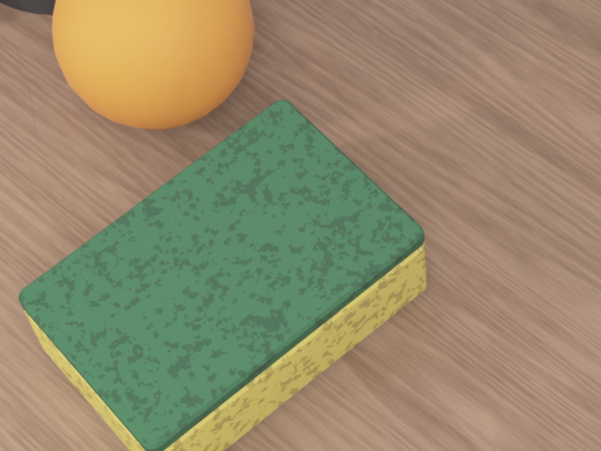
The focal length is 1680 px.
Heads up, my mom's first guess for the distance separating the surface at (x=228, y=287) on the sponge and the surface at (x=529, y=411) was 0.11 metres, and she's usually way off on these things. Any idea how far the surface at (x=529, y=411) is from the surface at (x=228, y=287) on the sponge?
Approximately 0.099 metres

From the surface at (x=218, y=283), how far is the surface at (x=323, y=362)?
Approximately 0.043 metres

